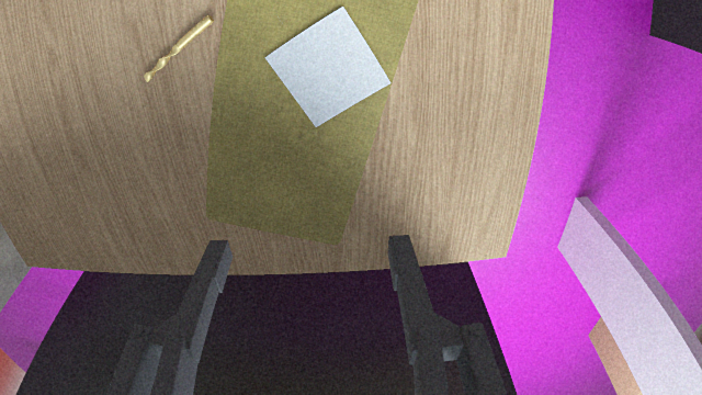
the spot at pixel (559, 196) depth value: 1297 mm
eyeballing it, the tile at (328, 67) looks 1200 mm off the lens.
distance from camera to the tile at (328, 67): 376 mm
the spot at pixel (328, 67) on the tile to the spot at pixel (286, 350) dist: 529 mm
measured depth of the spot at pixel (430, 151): 446 mm
